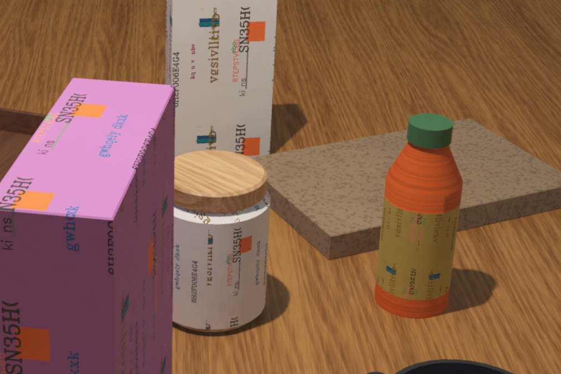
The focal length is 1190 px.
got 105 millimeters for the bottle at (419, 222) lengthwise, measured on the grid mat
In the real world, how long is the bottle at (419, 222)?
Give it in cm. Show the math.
Physical span ≈ 10.5 cm (as stated)
No estimate is needed, so the answer is 10.5 cm.
